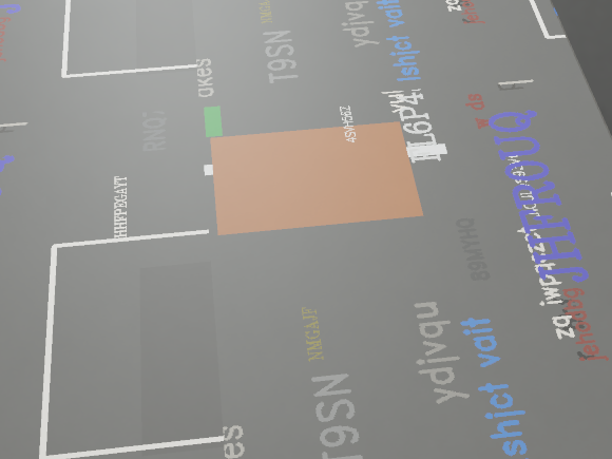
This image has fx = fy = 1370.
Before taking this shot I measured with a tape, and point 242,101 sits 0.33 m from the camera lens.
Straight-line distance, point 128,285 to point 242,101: 0.07 m.
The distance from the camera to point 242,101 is 0.33 m.
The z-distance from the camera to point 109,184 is 0.31 m.
